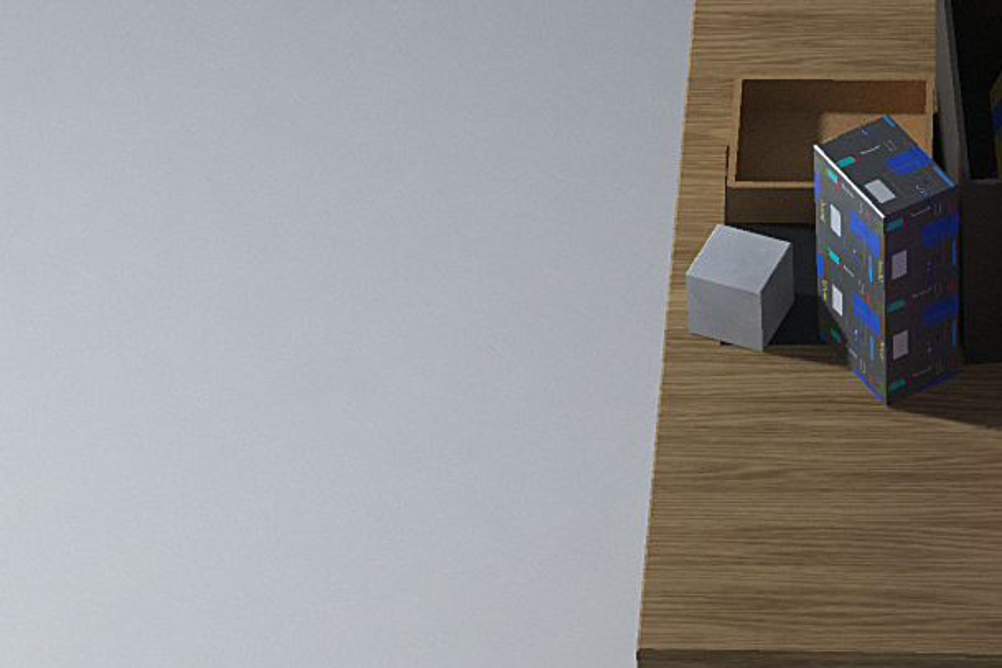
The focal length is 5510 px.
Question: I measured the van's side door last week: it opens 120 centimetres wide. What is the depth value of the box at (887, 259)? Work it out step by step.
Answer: Real span ≈ 20.6 cm
Edges: (883, 116), (891, 404)
Span in pixels = √((891 - 883)² + (404 - 116)²) = 288 px
Depth = focal length · real span / span in pixels = 5510 · 20.6 / 288 = 394.1 cm
